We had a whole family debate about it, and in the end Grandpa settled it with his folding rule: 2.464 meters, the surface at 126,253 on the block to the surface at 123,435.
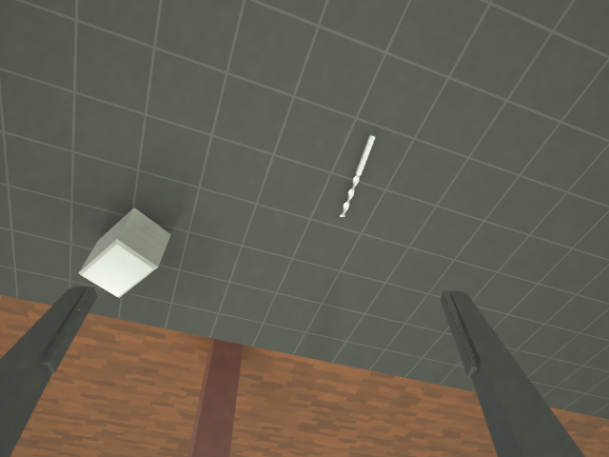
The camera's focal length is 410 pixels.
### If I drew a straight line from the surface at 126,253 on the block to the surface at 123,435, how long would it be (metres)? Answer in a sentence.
A string stretched from the surface at 126,253 on the block to the surface at 123,435 would measure 2.464 meters.

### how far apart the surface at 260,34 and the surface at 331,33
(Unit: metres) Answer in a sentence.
The vector from the surface at 260,34 to the surface at 331,33 has a length of 0.029 meters.

